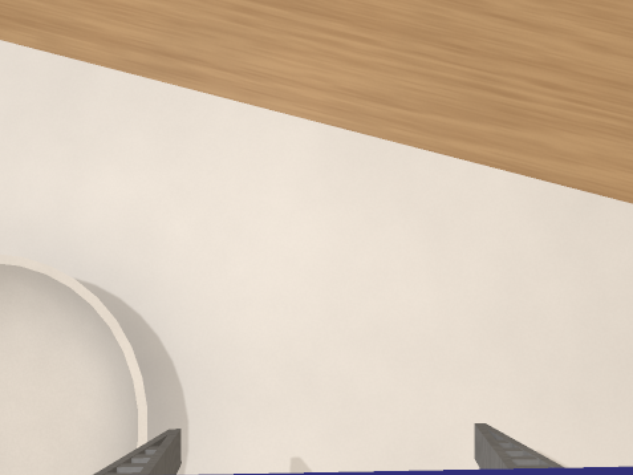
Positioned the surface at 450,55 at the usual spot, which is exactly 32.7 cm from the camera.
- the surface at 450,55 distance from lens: 32.7 cm
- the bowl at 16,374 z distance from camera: 31.5 cm
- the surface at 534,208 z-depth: 30.9 cm
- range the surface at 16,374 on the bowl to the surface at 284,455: 12.6 cm
